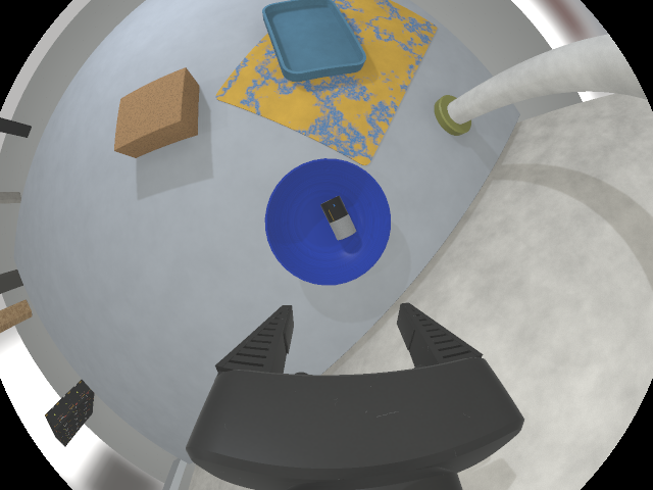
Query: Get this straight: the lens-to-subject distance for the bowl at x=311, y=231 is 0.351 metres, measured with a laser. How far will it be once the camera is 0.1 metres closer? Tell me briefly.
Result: Going by the figure you gave, it's 0.251 metres.
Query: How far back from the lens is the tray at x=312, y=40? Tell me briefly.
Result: Relative to the camera, the tray at x=312, y=40 sits at a depth of 0.301 metres.
